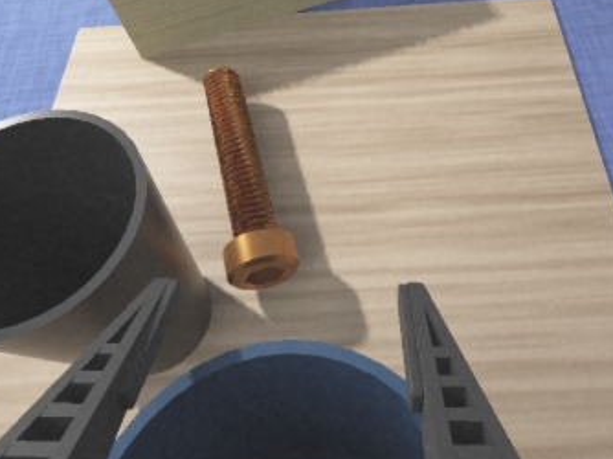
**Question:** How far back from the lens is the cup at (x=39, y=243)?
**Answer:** ~207 millimetres

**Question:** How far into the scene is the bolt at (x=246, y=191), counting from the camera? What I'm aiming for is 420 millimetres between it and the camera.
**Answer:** ~236 millimetres

